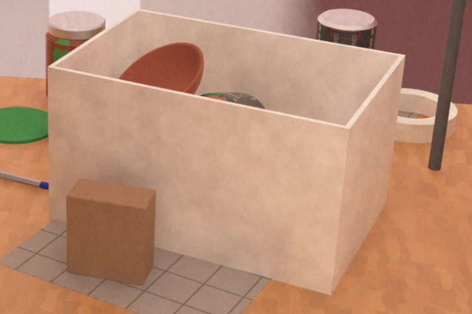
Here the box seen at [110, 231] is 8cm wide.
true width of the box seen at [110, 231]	8cm
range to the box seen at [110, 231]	99.6cm
